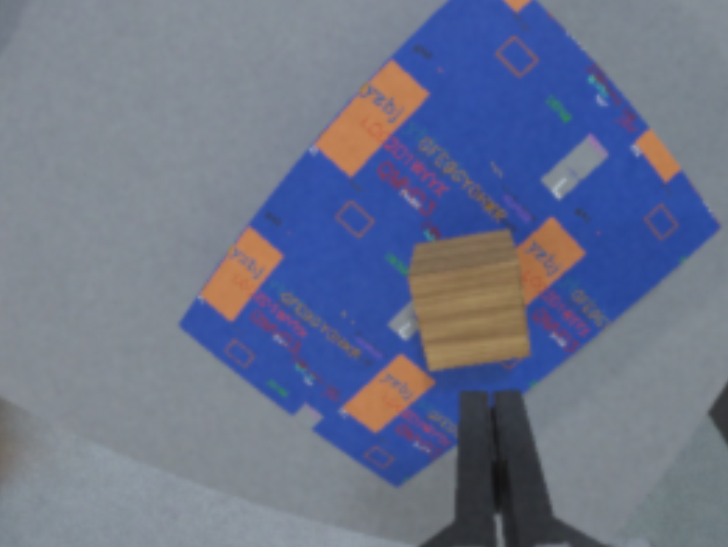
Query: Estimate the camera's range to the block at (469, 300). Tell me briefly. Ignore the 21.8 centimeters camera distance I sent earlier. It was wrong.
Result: Depth: 16.7 centimeters.
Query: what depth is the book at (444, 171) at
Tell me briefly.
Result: Close to 19 centimeters.
